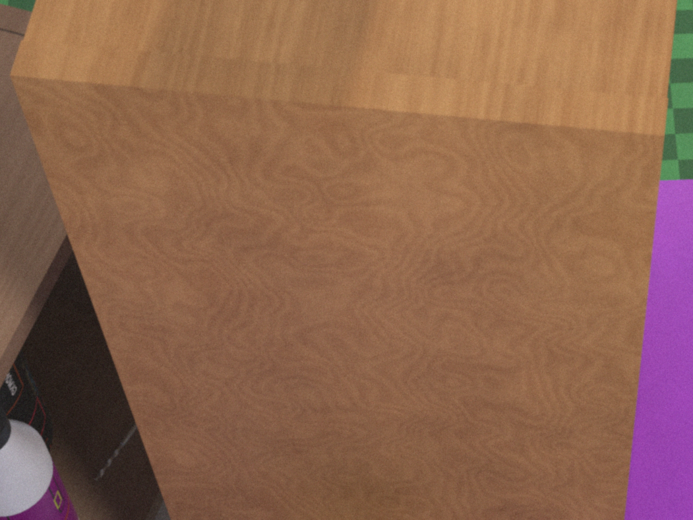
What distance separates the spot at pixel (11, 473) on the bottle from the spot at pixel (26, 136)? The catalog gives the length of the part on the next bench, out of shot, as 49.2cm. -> 20.9cm
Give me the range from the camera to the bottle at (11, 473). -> 112.9cm
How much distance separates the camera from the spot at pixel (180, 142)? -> 71.4cm
